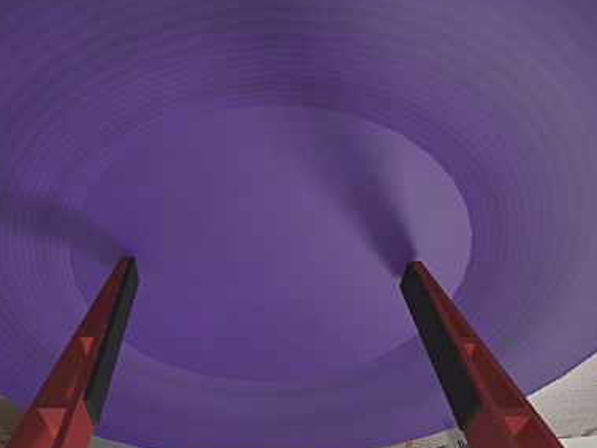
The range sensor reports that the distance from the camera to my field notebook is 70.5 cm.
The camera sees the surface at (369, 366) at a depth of 16.5 cm.
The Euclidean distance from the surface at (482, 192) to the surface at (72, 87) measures 10.1 cm.
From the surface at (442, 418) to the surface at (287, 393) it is 6.1 cm.
